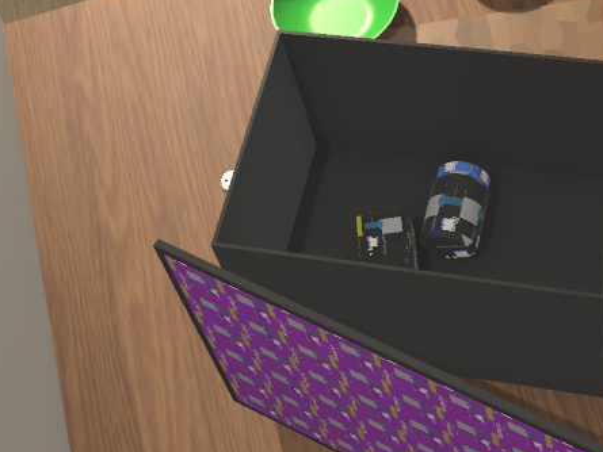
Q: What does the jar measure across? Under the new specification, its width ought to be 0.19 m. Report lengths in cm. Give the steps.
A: Distance ≈ 181.2 cm
Edge pixels: (429, 204), (483, 217)
Span in the image = √((483 - 429)² + (217 - 204)²) = 56 px
Focal length ≈ 1710 px
True span = distance × span in the image / focal length = 181.2 × 56 / 1710 = 5.9 cm
